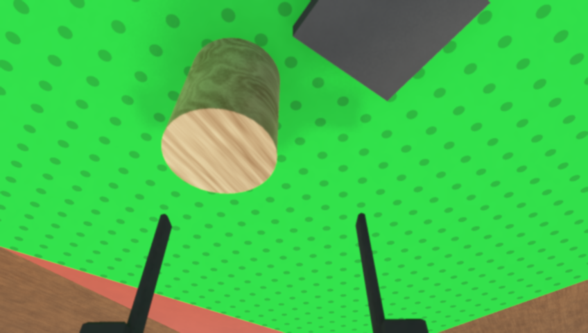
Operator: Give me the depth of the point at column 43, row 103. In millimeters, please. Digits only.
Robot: 175
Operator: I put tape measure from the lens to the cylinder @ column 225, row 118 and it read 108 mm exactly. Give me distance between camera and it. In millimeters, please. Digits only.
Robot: 108
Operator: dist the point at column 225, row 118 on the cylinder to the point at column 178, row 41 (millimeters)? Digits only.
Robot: 56
